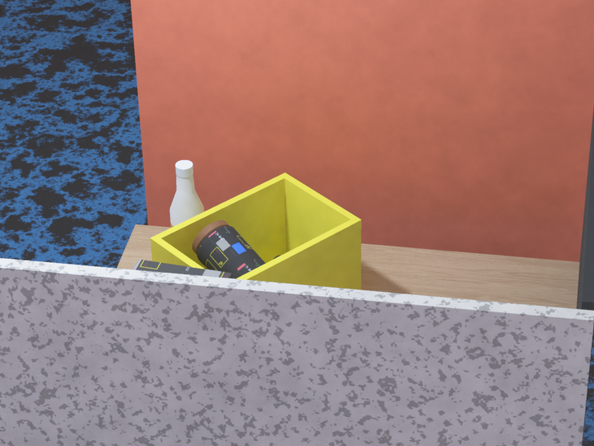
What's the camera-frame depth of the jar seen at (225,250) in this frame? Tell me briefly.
Depth: 9.8 feet.
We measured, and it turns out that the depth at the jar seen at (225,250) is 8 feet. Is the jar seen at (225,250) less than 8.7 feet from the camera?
yes
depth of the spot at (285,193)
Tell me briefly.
Depth: 8.5 feet.
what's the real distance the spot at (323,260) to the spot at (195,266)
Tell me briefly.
0.6 feet
